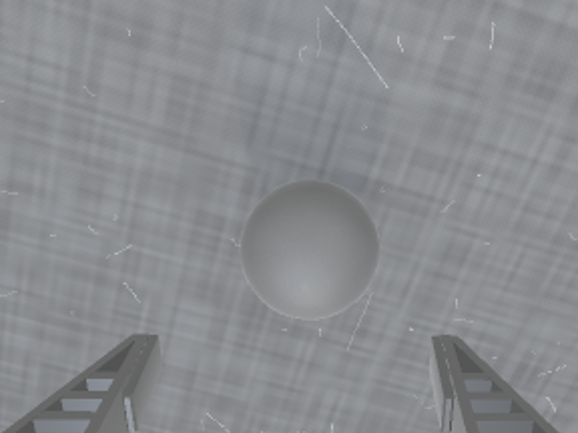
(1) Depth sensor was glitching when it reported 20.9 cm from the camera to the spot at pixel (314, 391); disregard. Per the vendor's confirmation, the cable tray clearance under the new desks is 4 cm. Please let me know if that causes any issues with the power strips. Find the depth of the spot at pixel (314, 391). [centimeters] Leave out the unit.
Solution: 25.7
